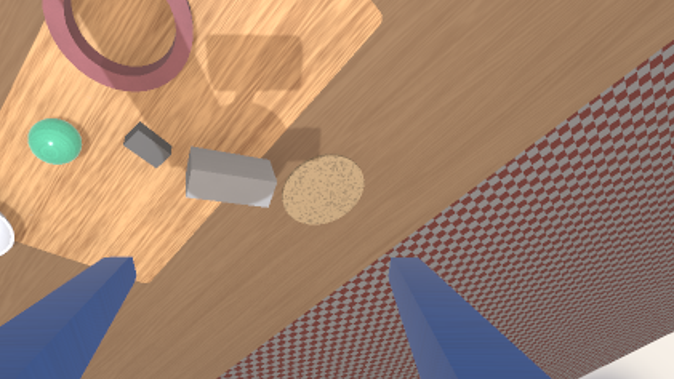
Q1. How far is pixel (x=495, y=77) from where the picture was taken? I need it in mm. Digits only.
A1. 437

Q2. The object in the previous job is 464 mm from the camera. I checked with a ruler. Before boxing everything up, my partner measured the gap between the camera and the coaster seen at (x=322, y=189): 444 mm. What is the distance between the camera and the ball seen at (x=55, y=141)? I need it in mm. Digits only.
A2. 277

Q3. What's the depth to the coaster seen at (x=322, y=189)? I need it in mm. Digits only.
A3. 444

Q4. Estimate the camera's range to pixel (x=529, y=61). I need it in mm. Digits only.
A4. 439

